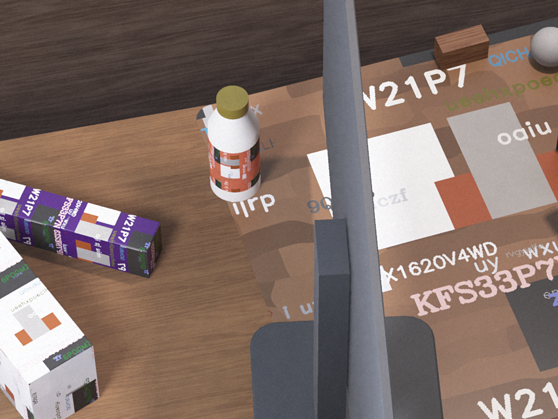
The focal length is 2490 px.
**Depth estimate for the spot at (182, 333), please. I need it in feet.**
7.6 feet

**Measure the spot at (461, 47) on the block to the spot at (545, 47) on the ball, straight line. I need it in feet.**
0.3 feet

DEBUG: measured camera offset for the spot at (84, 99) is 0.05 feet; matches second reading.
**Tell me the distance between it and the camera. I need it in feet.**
0.05 feet can't be right. It looks like about 9.6 feet.

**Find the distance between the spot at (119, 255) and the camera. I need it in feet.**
7.6 feet

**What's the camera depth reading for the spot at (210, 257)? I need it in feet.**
7.7 feet

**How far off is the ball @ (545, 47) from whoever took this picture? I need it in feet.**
8.1 feet

